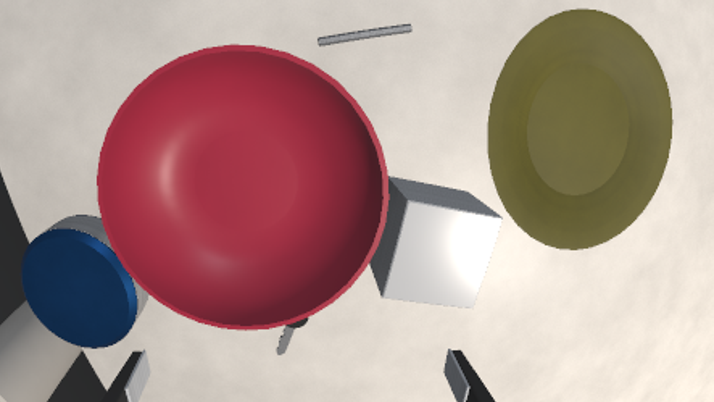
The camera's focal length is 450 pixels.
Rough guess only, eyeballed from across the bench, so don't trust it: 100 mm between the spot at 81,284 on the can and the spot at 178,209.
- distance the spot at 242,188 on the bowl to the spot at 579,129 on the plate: 222 mm.
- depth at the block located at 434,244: 225 mm.
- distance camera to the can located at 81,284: 226 mm.
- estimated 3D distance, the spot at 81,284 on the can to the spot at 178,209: 77 mm.
